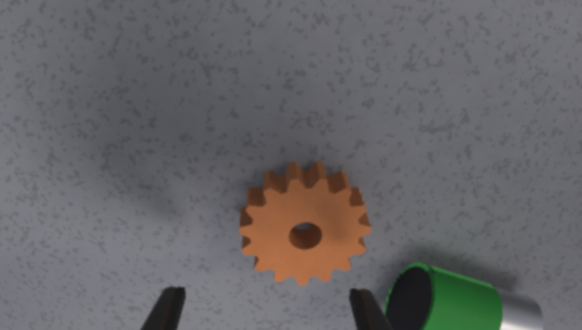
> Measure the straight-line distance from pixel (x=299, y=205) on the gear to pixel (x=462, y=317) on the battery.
About 72 mm apart.
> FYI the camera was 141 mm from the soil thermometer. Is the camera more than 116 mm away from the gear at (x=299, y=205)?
Yes.
